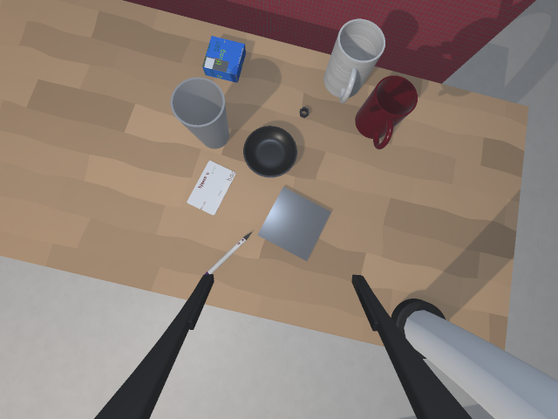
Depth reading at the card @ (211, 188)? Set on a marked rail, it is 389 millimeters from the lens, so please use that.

389 millimeters

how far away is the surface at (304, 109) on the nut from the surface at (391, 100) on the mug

151 millimeters

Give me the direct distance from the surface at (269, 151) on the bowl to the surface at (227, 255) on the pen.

192 millimeters

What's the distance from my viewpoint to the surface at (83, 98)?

398 millimeters

